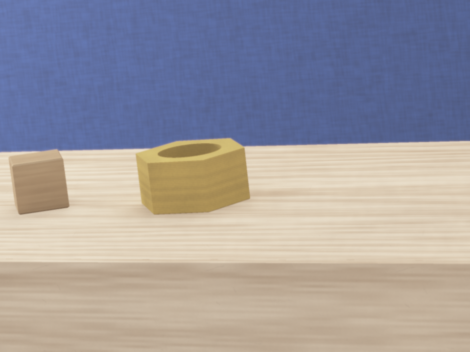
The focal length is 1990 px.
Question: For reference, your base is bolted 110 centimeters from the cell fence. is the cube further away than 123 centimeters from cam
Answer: No

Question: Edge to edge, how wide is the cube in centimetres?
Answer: Roughly 2 centimeters

